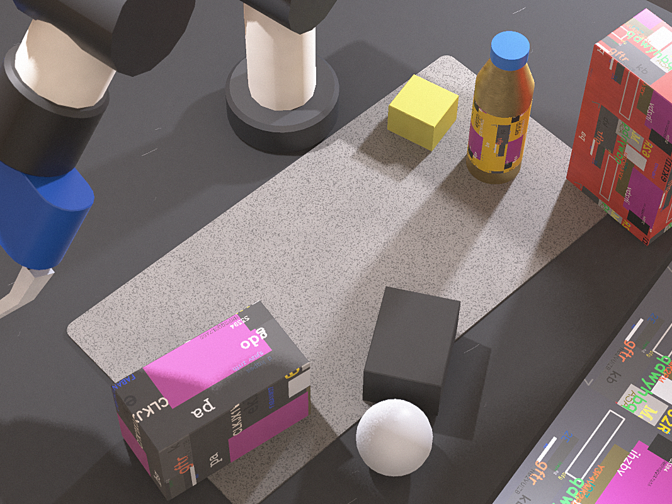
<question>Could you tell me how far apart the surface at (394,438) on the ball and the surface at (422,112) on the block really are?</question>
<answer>323 mm</answer>
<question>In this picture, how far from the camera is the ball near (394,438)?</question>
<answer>1108 mm</answer>
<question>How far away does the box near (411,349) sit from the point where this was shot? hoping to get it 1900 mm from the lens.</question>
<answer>1157 mm</answer>
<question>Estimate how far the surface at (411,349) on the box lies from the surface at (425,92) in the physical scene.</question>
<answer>266 mm</answer>
